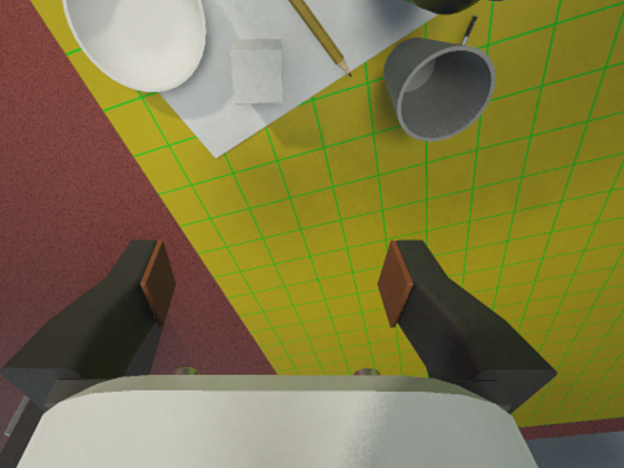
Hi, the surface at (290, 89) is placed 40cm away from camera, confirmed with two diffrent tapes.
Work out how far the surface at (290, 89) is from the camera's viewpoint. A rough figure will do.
40cm
